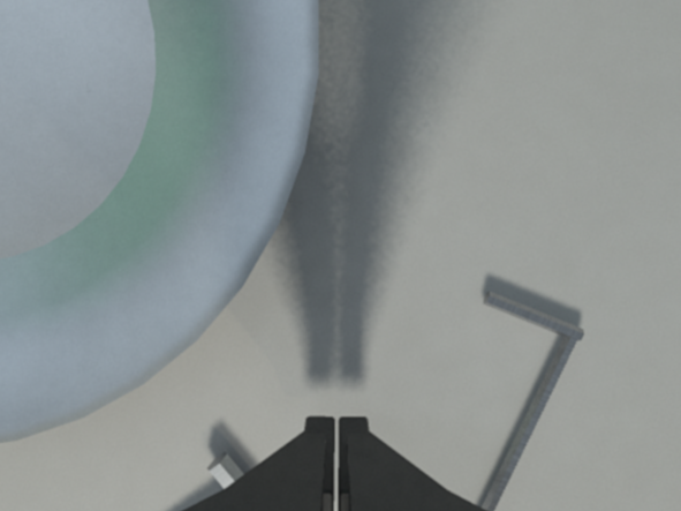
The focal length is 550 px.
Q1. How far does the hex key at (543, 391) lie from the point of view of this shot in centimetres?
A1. 13.3 cm

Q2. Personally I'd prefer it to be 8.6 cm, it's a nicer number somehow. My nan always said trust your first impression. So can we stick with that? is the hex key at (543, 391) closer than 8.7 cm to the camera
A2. no

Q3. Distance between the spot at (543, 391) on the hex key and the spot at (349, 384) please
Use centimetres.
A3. 4.7 cm

